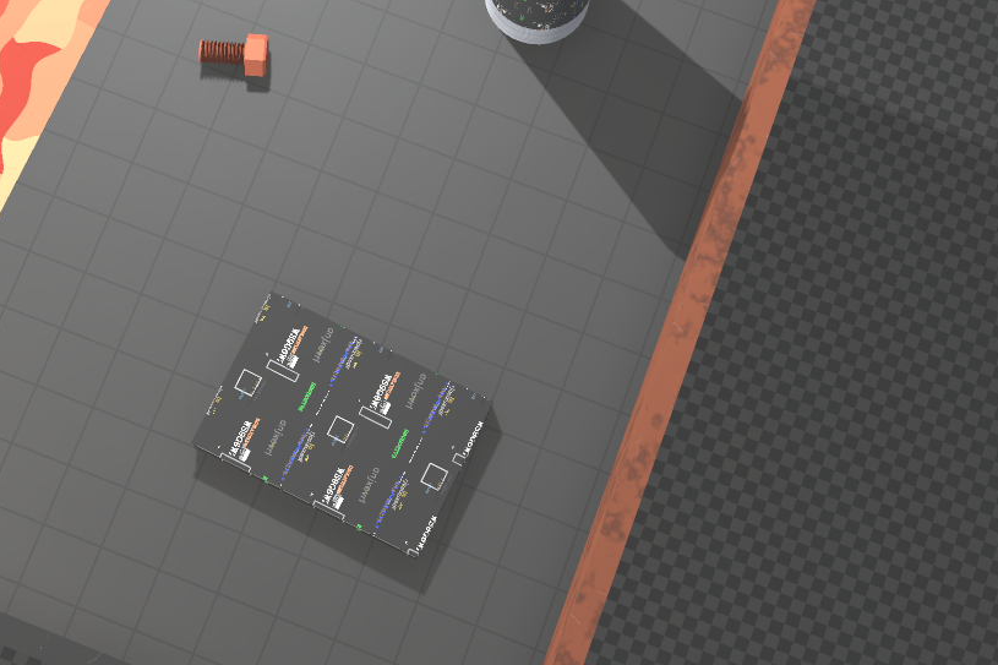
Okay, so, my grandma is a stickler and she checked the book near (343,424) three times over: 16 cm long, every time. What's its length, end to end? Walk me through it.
True size = 16.0 cm, as given
Answer: 16.0 cm
